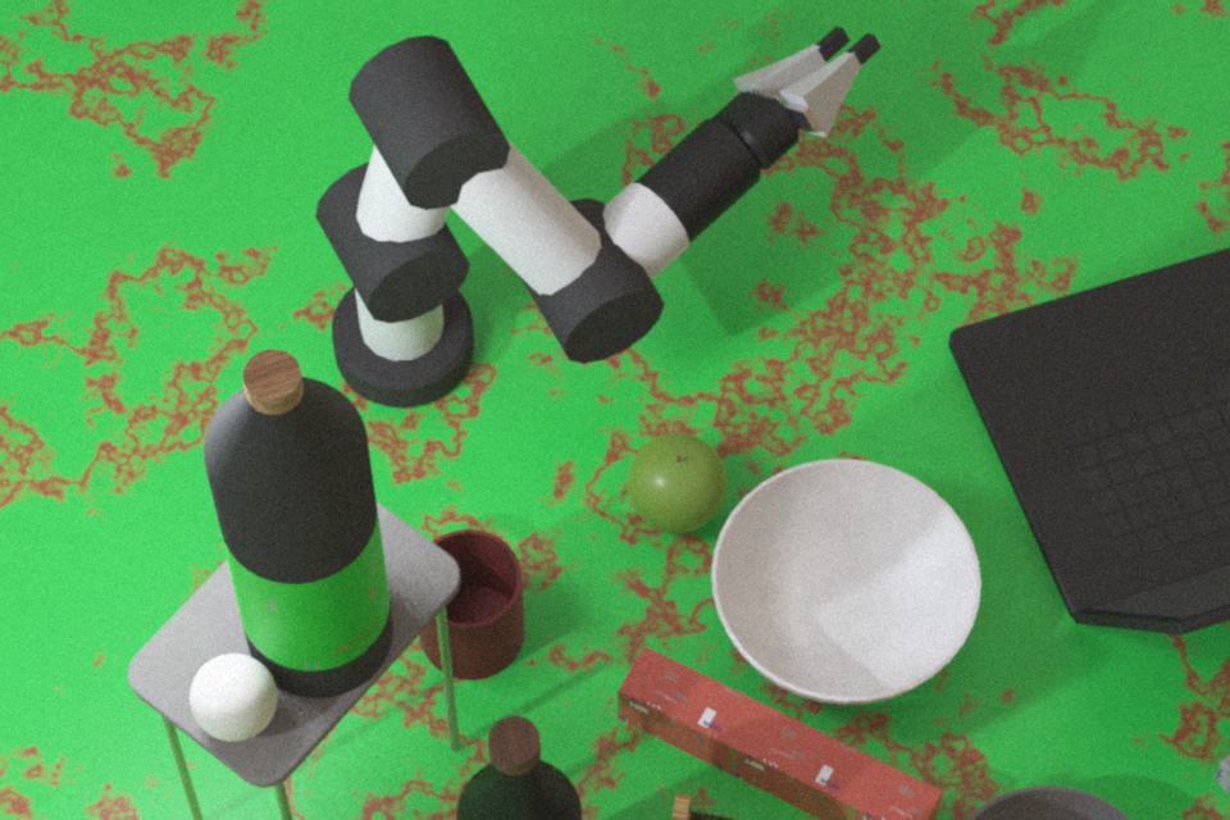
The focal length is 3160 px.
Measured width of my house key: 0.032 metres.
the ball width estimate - 0.05 metres
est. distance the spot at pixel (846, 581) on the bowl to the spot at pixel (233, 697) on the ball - 0.53 metres
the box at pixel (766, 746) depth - 2.08 metres
